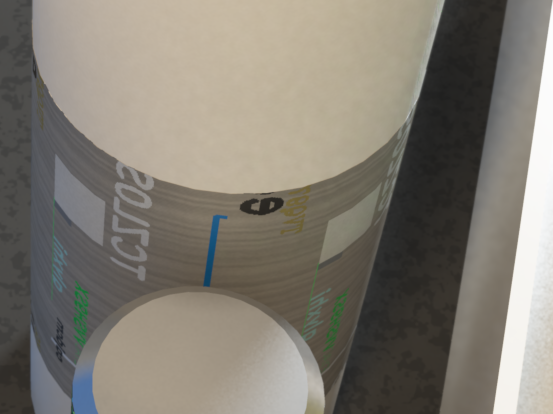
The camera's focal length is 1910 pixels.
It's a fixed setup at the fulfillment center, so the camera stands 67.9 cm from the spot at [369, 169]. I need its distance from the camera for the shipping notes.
67.9 cm
